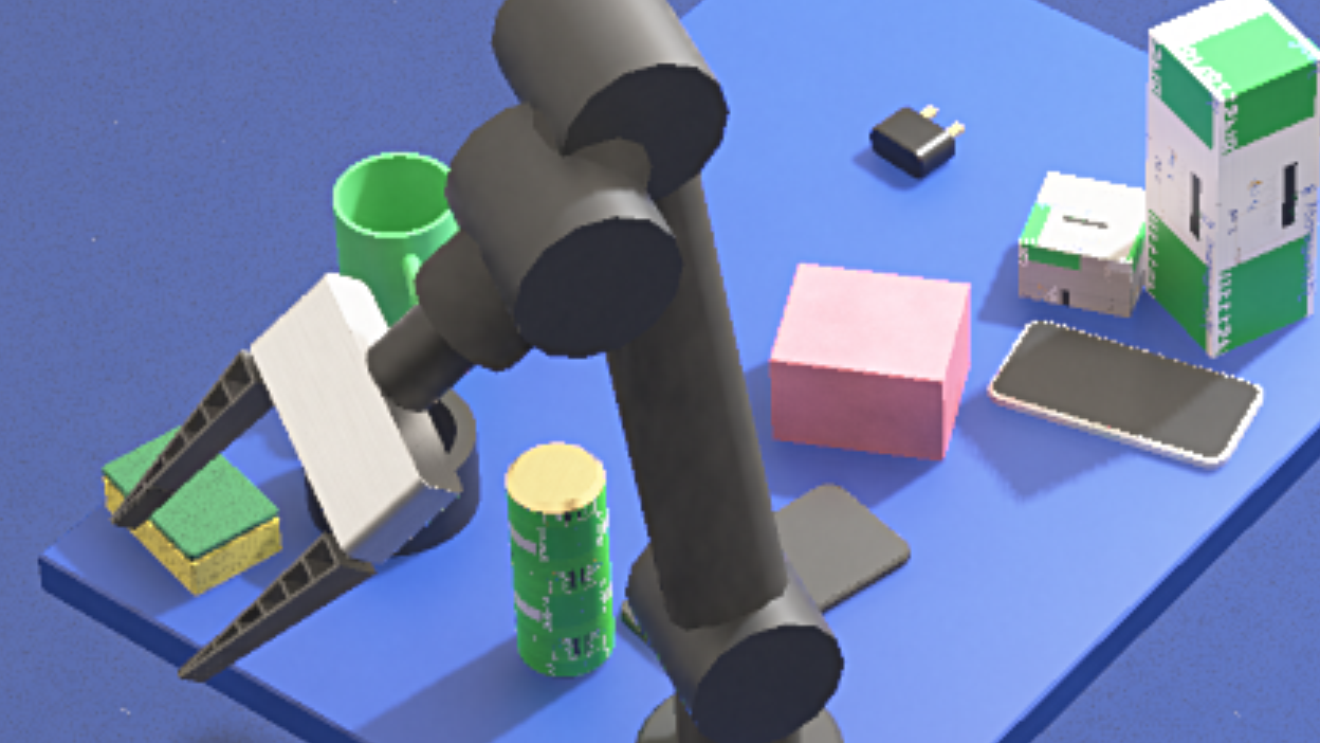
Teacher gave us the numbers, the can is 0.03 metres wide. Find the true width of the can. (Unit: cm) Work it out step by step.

Physical size ≈ 3.0 cm, as given
No estimate is needed, so the answer is 3.0 cm.
